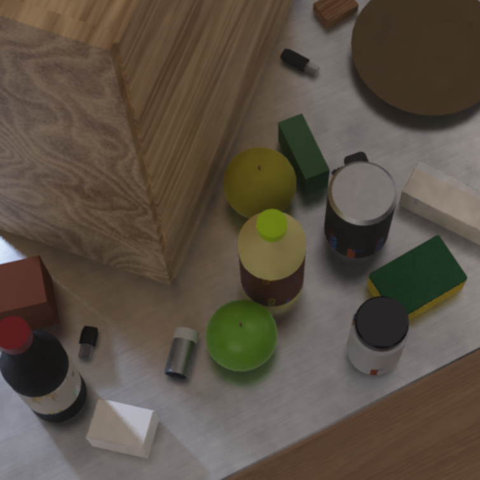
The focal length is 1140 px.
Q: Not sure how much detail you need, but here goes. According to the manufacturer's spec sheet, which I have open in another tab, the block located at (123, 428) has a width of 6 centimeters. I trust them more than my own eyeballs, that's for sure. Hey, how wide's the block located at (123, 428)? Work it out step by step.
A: True size ≈ 6.0 cm, as given
No estimate is needed, so the answer is 6.0 cm.
